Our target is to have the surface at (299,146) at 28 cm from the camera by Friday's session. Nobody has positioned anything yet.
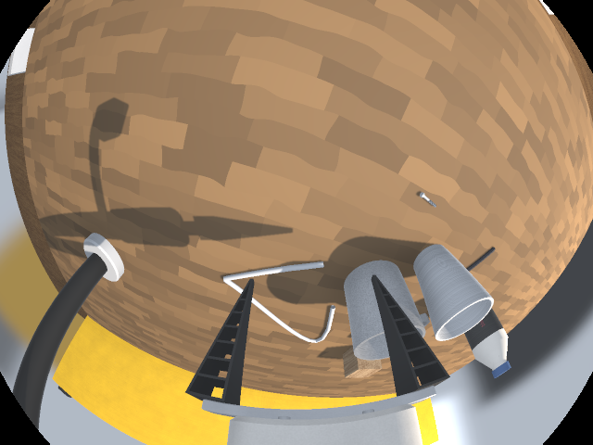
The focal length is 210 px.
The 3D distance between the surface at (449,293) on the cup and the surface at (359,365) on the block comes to 23 cm.
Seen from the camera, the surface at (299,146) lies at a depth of 16 cm.
